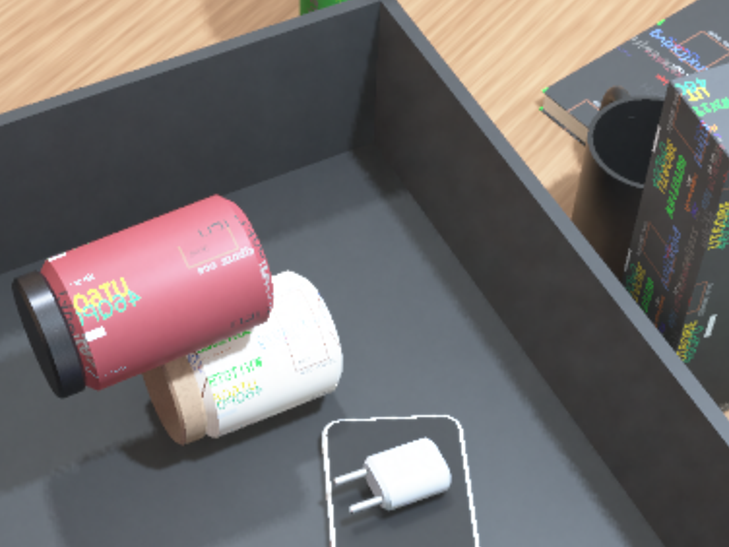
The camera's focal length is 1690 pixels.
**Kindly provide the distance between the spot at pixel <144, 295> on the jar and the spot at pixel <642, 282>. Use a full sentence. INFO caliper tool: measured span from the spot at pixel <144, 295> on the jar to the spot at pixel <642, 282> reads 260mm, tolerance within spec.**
In the real scene, the spot at pixel <144, 295> on the jar and the spot at pixel <642, 282> are separated by 260mm, point to point.

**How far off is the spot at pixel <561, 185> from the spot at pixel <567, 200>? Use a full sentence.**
Measured in 3D, the distance from the spot at pixel <567, 200> to the spot at pixel <561, 185> is 13mm.

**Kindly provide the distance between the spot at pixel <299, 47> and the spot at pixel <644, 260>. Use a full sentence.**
The distance from the spot at pixel <299, 47> to the spot at pixel <644, 260> is 240mm.

